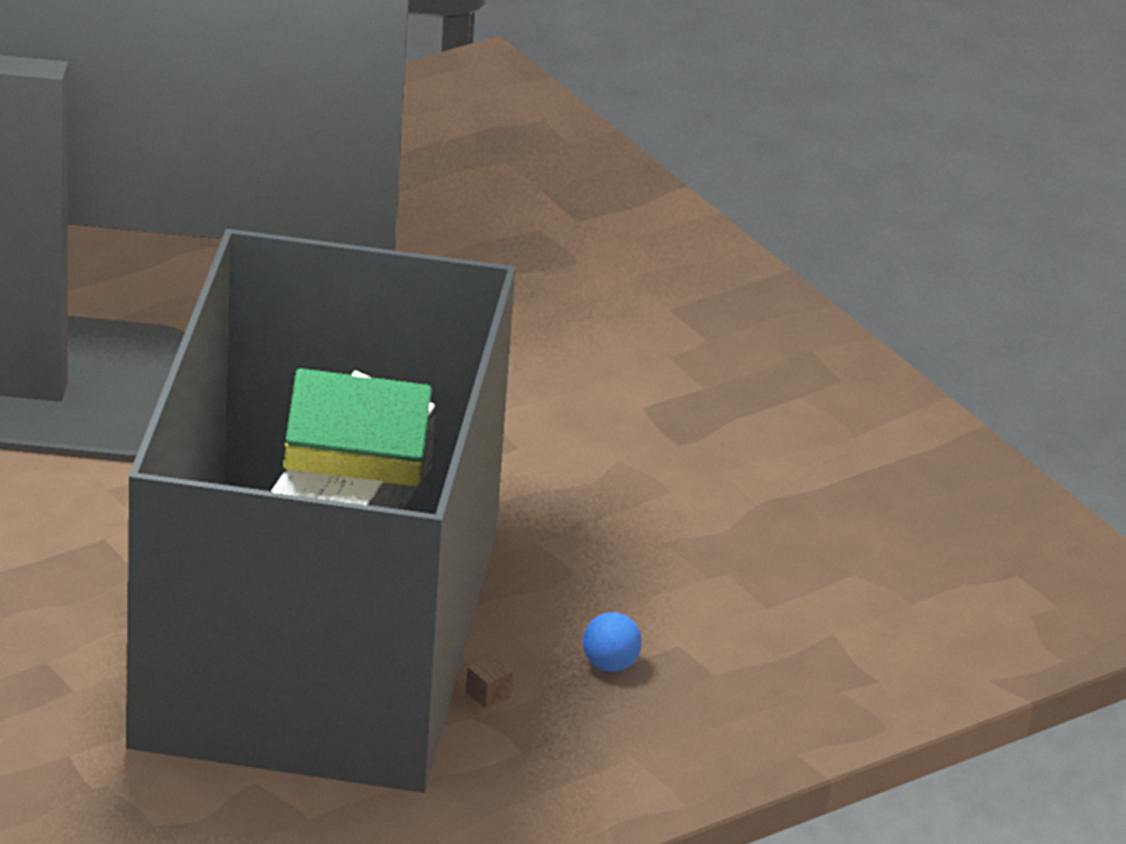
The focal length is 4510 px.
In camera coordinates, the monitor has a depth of 3.15 meters.
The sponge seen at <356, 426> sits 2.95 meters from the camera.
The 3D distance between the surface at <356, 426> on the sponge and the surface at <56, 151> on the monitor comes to 0.35 meters.
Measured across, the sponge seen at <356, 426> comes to 0.09 meters.
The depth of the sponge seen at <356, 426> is 2.95 meters.
